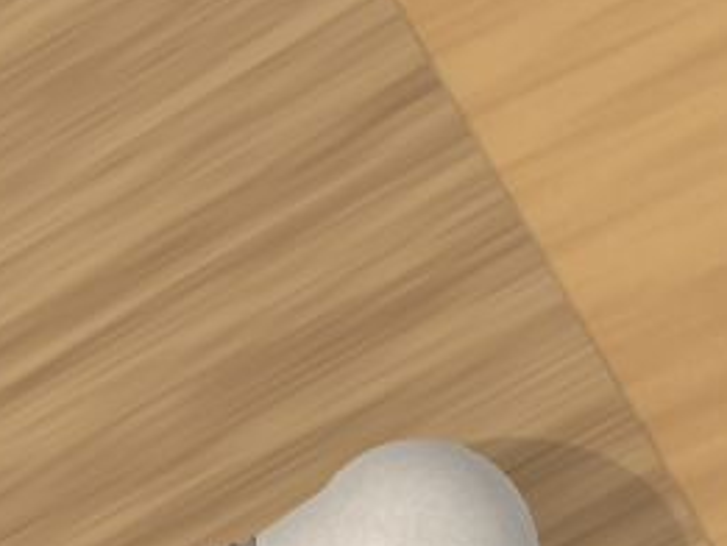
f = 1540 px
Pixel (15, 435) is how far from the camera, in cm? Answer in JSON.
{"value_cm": 16.8}

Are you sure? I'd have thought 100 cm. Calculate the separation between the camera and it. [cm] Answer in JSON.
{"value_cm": 16.8}

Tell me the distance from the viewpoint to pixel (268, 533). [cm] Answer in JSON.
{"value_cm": 15.3}

